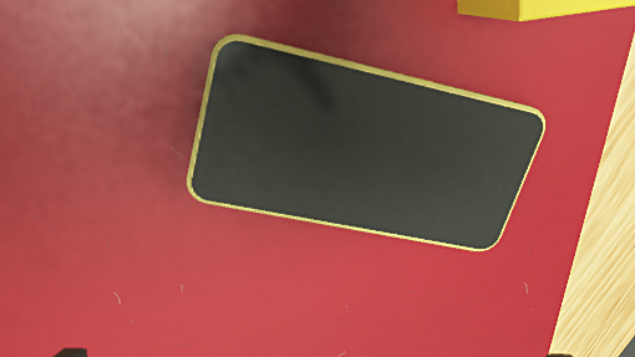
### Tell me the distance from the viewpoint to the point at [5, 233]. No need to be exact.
21 cm or so.

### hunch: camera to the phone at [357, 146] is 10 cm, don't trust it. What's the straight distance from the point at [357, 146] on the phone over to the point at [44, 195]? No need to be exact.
My estimate is 13 cm.

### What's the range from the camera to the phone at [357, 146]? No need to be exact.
The camera is 21 cm from the phone at [357, 146].

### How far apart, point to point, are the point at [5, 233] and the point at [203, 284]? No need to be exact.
~9 cm

